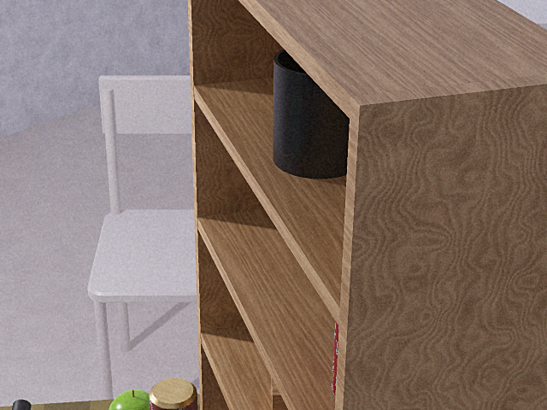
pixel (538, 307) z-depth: 71 centimetres
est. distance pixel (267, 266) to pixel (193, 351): 202 centimetres
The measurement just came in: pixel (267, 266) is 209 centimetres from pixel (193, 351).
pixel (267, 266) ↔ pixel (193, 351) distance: 209 centimetres
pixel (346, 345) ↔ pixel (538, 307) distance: 15 centimetres
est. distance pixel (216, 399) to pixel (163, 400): 13 centimetres
